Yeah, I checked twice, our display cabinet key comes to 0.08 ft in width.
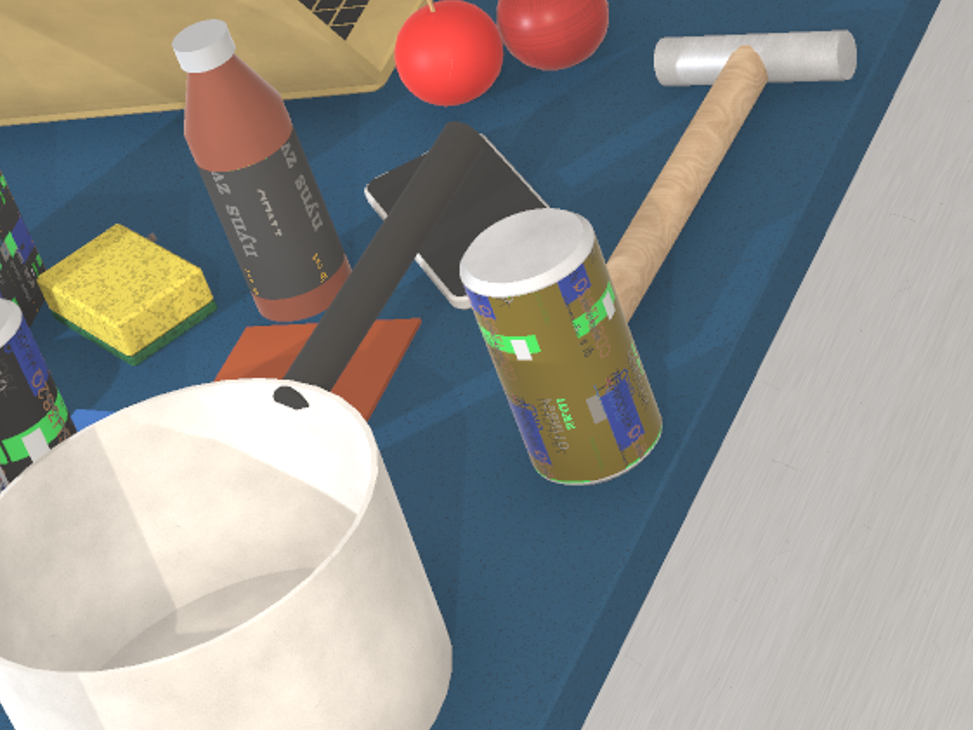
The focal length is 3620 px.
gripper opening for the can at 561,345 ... 0.2 ft
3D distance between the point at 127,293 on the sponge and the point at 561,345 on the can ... 1.2 ft
